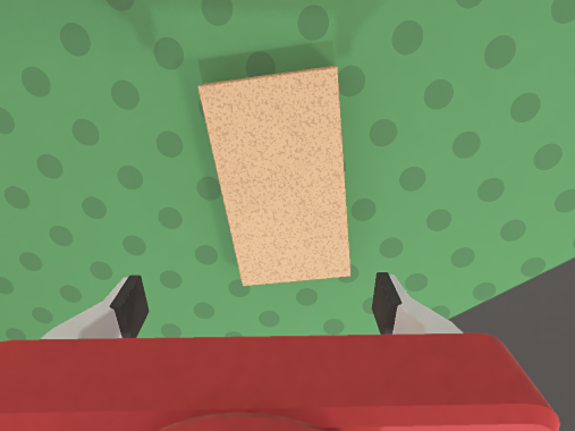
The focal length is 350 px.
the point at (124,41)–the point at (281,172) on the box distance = 15 cm
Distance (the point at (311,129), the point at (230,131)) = 5.9 cm
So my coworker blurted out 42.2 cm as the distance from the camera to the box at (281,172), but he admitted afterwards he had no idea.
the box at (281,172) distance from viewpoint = 26.9 cm
